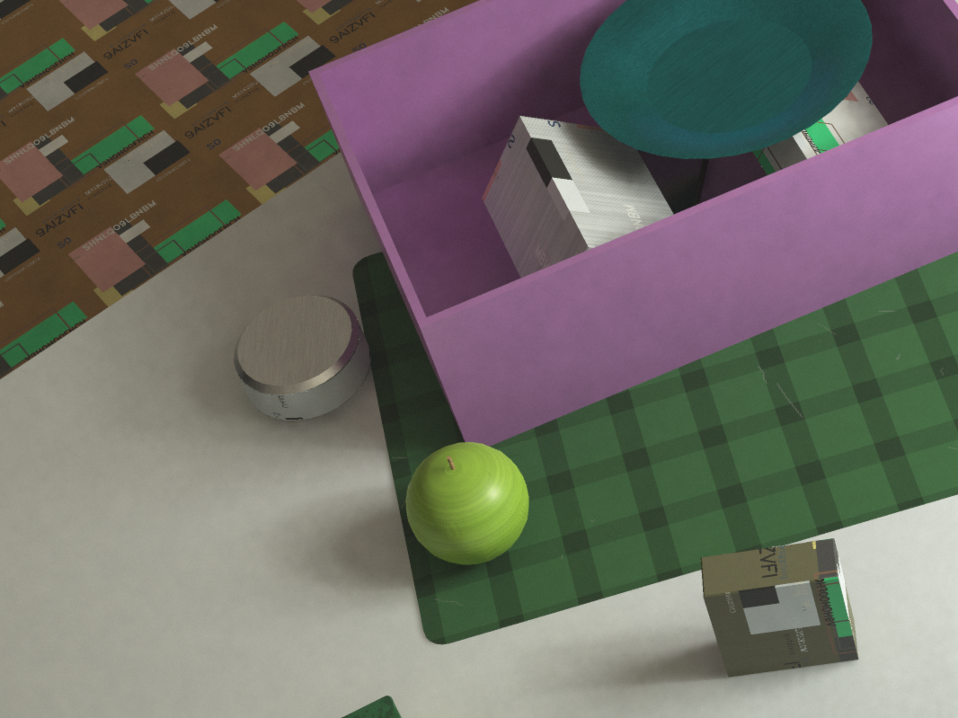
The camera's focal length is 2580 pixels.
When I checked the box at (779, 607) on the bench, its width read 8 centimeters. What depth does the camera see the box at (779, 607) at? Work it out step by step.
Physical size = 8.0 cm, as given
Endpoints: (710, 618), (848, 598)
Size in the image = √((848 − 710)² + (618 − 598)²) = 139 px
Depth = focal length × physical size / size in the image = 2580 × 8.0 / 139 = 148.5 cm
